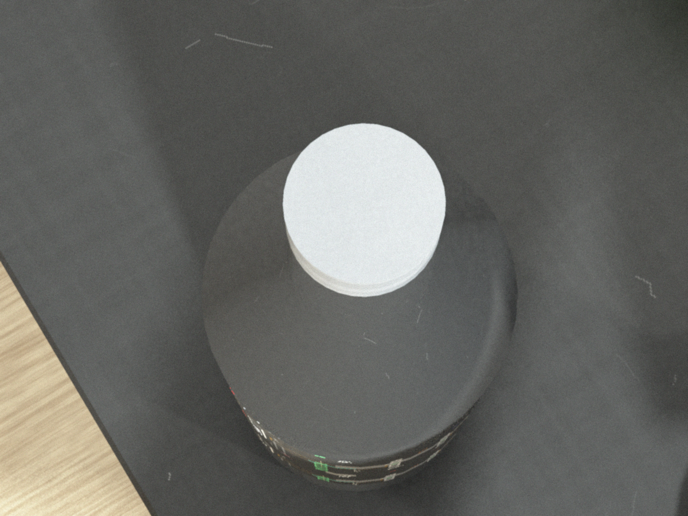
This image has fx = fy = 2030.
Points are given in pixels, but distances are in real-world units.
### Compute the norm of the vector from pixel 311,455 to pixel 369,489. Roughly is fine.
About 6 in

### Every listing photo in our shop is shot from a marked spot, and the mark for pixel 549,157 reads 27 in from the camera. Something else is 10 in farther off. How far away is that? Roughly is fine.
37 in

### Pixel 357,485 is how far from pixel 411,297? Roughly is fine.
About 9 in

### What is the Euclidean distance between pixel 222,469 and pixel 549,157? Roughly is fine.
About 6 in

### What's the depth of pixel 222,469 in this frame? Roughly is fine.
About 26 in

